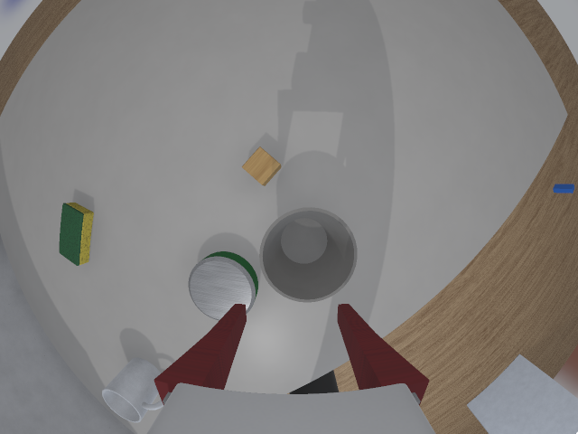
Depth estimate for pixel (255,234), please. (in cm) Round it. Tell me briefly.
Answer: The z-distance from the camera to pixel (255,234) is 29 centimeters.
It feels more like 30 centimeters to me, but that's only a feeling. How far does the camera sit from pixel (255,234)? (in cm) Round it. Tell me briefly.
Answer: The z-distance from the camera to pixel (255,234) is 29 centimeters.
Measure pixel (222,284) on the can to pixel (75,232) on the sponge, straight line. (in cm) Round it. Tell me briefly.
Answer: Between pixel (222,284) on the can and pixel (75,232) on the sponge, the distance is 26 centimeters.
